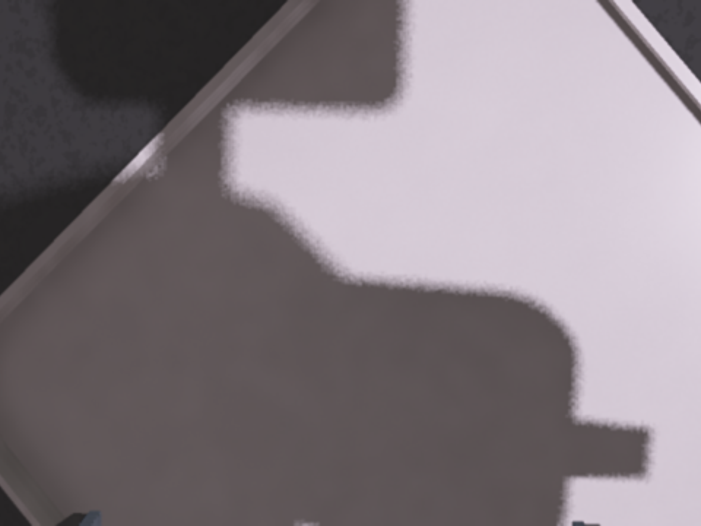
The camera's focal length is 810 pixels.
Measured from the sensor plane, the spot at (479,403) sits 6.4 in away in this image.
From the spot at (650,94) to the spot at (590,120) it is 0.4 in.
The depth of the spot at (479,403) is 6.4 in.
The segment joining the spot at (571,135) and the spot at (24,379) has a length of 5.4 in.
